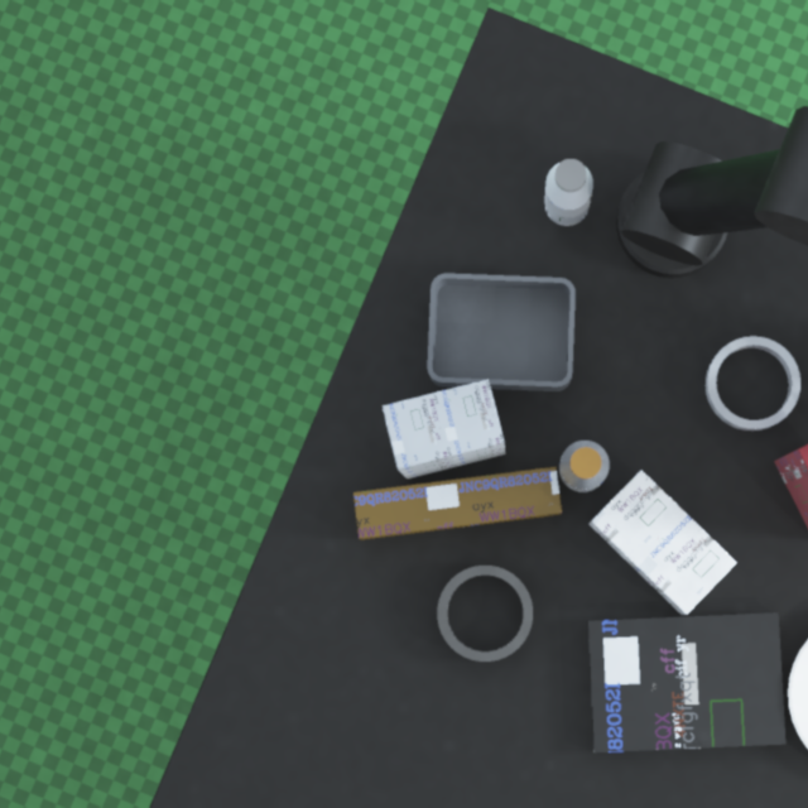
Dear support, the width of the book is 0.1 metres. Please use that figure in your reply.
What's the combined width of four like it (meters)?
Going by the figure you gave, it's 0.4 metres.
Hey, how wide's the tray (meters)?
0.11 metres
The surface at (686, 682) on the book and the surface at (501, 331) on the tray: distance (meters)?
I get 0.31 metres.
